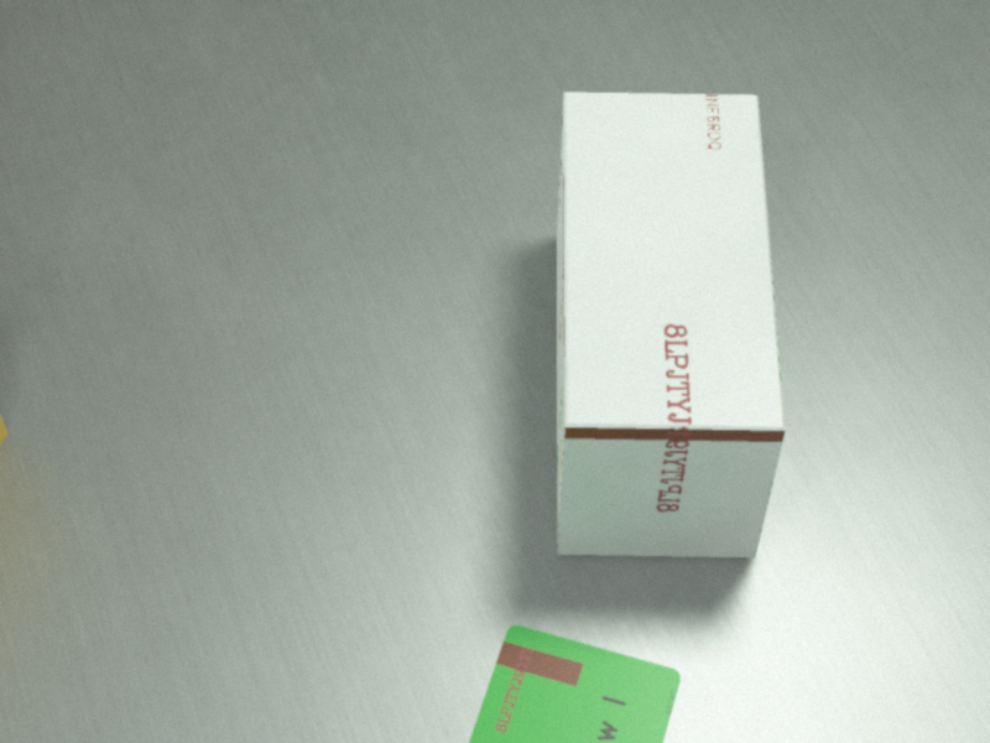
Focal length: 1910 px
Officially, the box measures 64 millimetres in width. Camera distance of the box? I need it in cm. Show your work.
Actual size ≈ 6.4 cm (from the question)
Endpoints: (557, 324), (776, 324)
Size in the image = 776 - 557 = 219 px
Distance from the camera = focal length × actual size / size in the image = 1910 × 6.4 / 219 = 55.8 cm
